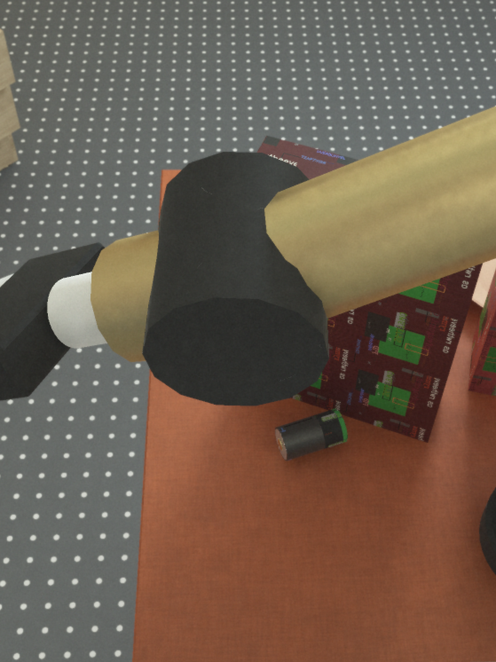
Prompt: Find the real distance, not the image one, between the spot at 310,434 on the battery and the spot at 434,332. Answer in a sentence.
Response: The direct distance between the spot at 310,434 on the battery and the spot at 434,332 works out to 16.6 cm.

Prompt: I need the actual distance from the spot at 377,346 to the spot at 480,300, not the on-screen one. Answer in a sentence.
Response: In the real scene, the spot at 377,346 and the spot at 480,300 are separated by 22 cm, point to point.

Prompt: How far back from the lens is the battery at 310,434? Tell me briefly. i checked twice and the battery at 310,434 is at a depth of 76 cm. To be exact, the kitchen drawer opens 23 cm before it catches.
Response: The battery at 310,434 is at a depth of 76 cm.

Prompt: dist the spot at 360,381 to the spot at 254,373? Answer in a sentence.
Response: The vector from the spot at 360,381 to the spot at 254,373 has a length of 36.5 cm.

